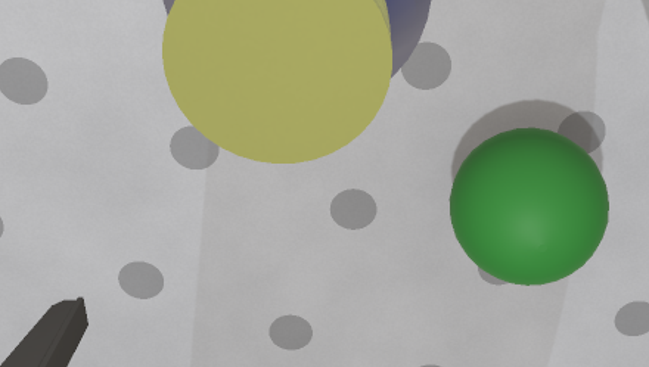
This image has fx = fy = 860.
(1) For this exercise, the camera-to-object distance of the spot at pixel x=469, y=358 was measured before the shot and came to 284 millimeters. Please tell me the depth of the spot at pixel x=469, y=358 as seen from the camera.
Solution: 284 millimeters.
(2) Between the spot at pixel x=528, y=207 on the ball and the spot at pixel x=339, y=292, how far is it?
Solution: 82 millimeters.
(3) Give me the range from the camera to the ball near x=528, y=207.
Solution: 211 millimeters.
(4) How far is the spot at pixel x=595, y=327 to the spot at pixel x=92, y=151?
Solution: 166 millimeters.
